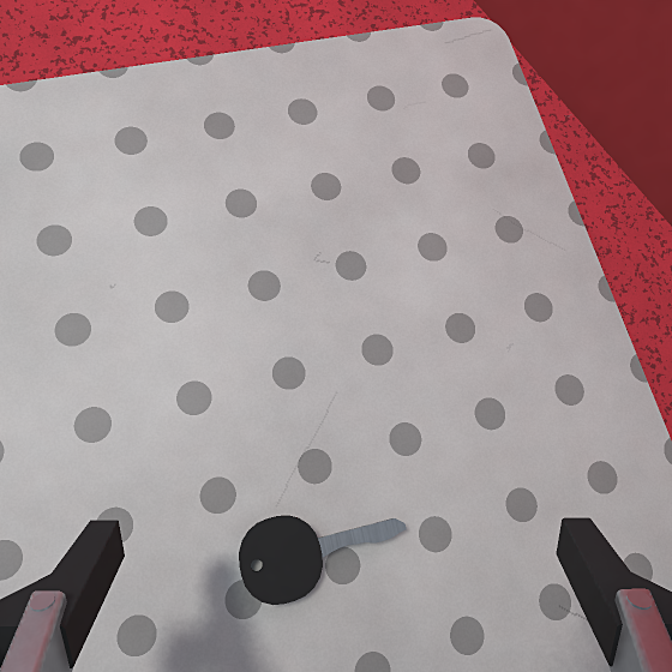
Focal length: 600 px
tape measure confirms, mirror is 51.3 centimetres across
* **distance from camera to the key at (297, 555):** 20.2 centimetres
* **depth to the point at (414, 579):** 20.9 centimetres
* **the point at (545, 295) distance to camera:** 24.4 centimetres
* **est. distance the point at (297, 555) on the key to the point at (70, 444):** 8.5 centimetres
